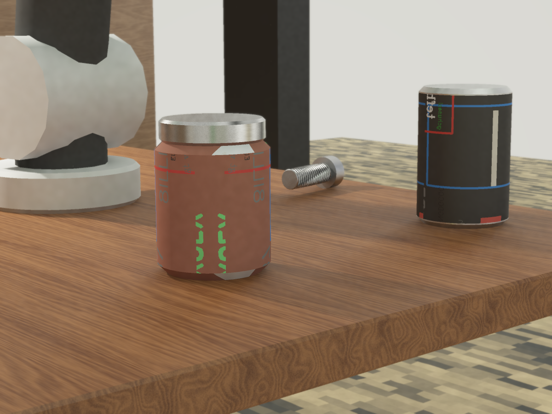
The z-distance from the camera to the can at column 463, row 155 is 0.844 m.
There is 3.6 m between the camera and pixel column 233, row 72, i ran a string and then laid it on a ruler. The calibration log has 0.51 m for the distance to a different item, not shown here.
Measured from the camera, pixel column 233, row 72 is 3.6 m away.
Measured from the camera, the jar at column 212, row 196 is 0.686 m away.
